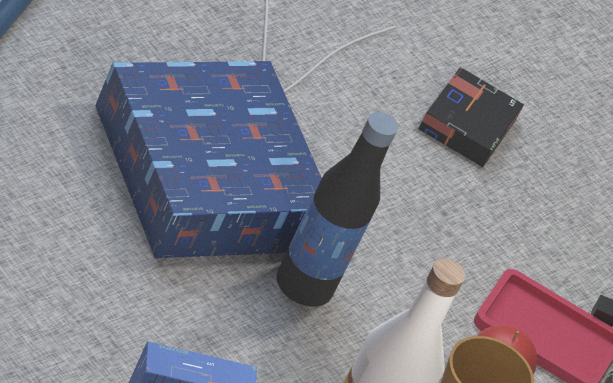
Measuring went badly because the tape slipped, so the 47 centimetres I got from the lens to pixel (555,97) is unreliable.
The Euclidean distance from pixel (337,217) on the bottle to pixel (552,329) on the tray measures 30 centimetres.
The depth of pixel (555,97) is 356 centimetres.
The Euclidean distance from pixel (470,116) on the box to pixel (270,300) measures 37 centimetres.
